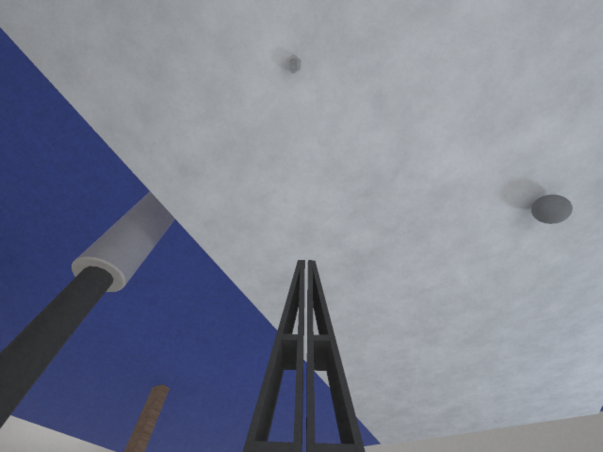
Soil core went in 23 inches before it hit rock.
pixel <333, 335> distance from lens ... 2.7 inches
